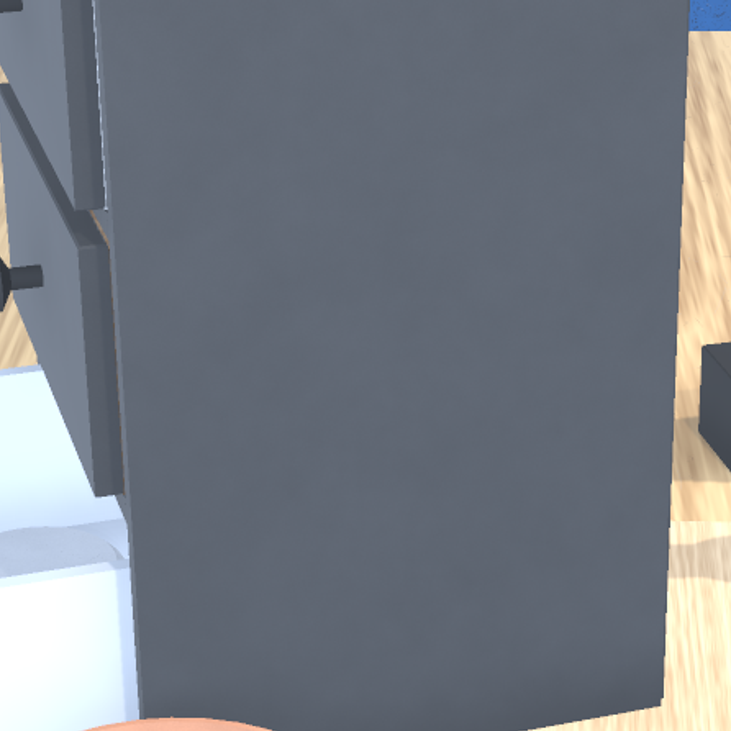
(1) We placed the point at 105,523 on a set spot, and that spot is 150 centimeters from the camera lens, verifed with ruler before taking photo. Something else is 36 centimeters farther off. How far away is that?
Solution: 186 centimeters
